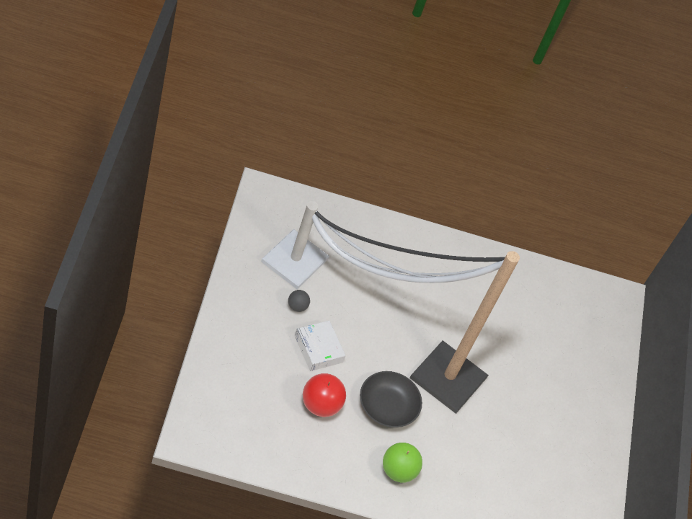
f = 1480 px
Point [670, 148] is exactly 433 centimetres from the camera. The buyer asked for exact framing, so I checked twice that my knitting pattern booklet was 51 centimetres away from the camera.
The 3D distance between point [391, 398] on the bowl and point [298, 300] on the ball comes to 26 centimetres.
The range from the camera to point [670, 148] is 433 centimetres.
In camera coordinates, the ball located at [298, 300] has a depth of 287 centimetres.
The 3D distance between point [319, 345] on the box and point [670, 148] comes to 186 centimetres.
